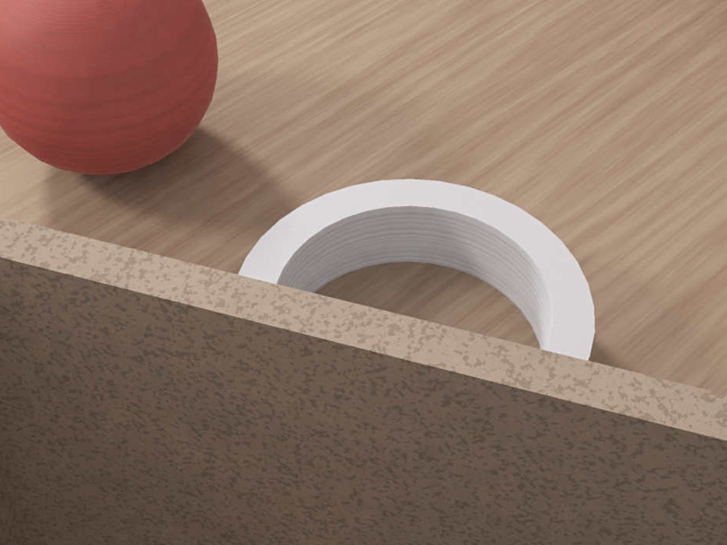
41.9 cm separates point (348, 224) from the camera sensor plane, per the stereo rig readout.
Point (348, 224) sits 41.9 cm from the camera.
